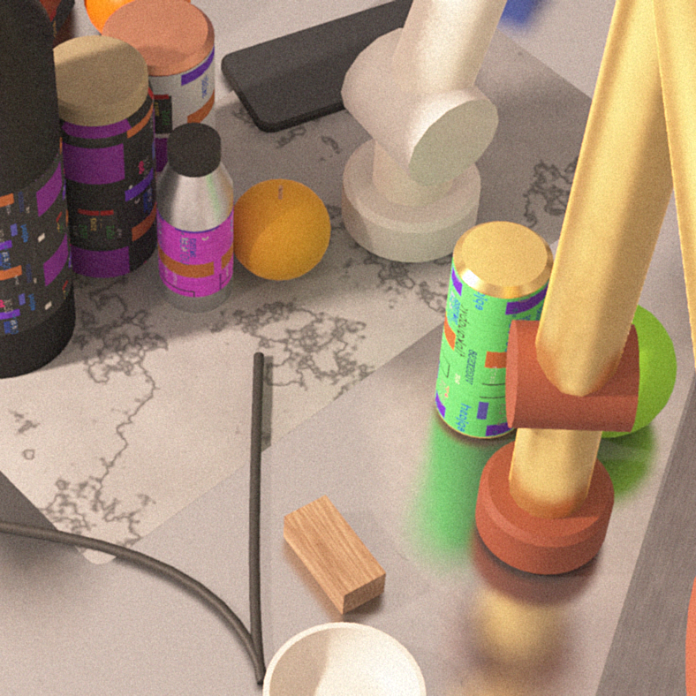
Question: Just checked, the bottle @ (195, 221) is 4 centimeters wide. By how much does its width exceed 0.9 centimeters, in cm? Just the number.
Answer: 3.1

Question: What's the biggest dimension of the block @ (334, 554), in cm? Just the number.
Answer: 5.9

